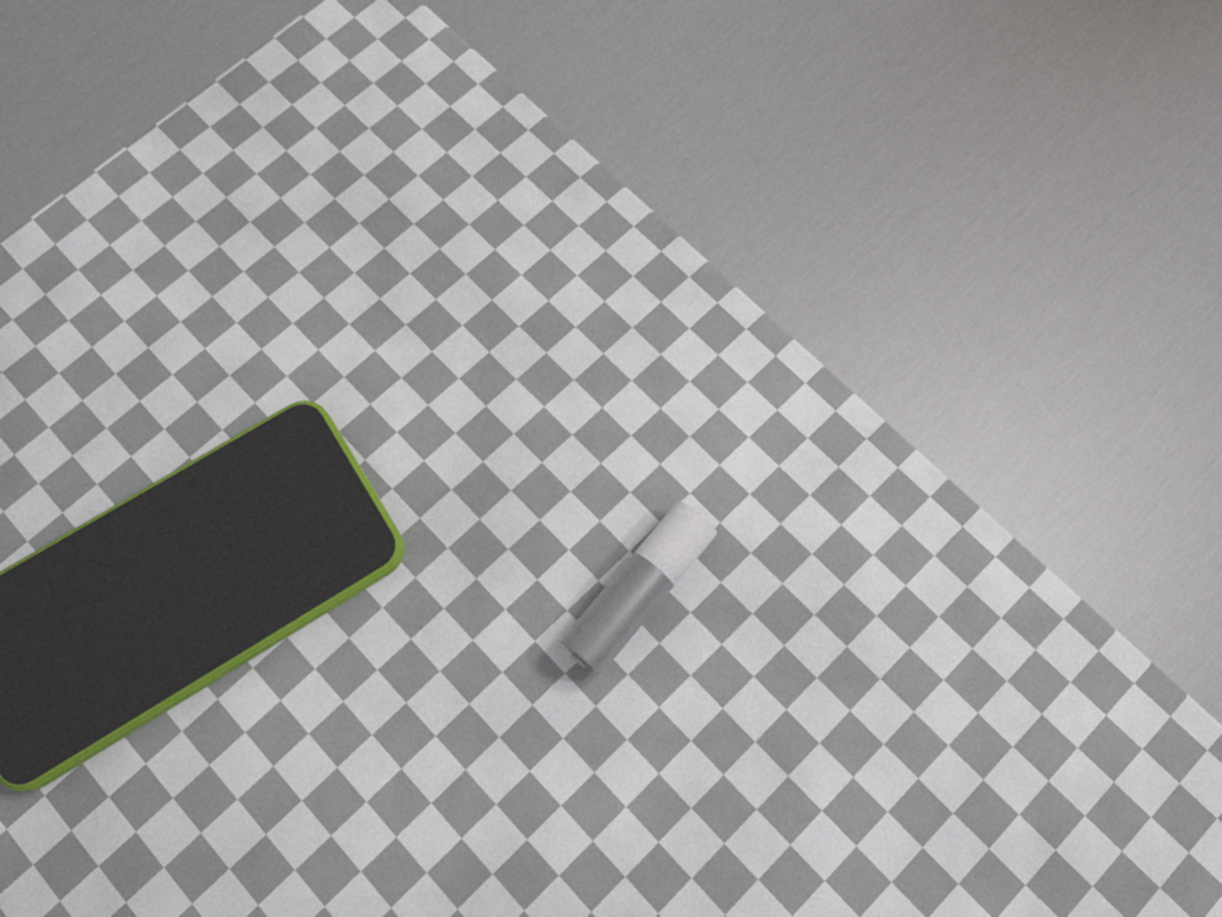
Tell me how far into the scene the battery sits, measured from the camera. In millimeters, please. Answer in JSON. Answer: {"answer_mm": 358}
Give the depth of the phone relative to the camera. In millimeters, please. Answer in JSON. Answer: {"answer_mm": 369}
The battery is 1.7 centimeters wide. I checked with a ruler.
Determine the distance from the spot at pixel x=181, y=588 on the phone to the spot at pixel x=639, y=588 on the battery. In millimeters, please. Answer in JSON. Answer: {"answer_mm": 157}
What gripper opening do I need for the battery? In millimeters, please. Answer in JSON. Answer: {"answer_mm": 17}
